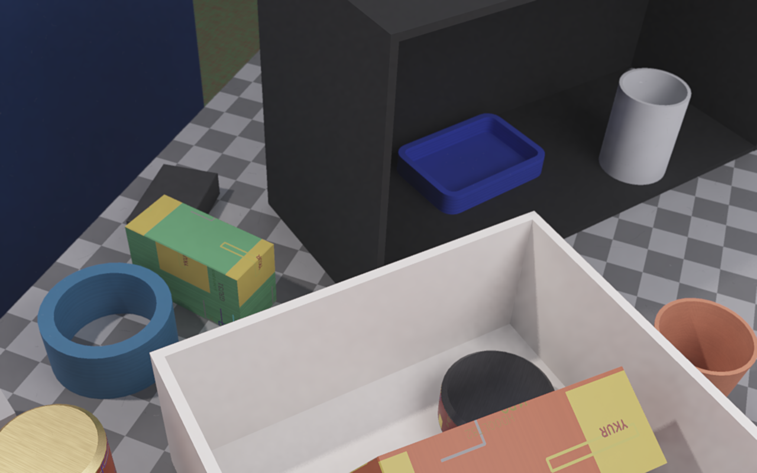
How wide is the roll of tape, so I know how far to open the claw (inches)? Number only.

4

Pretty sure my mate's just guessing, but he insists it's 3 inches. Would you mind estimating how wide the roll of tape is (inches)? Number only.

4

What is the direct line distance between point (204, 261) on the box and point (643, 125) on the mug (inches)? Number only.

17

